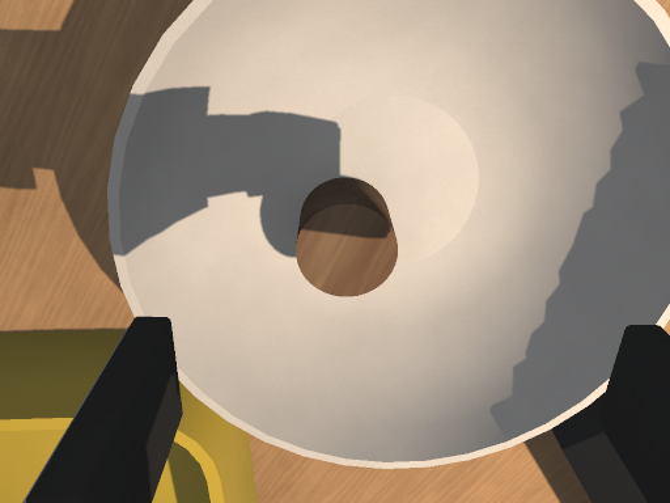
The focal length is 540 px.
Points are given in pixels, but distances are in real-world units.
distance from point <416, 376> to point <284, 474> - 10.3 centimeters.
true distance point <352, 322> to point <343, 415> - 3.6 centimeters.
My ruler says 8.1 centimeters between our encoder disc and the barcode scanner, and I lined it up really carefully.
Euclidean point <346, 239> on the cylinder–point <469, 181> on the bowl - 5.5 centimeters.
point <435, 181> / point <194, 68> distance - 9.5 centimeters.
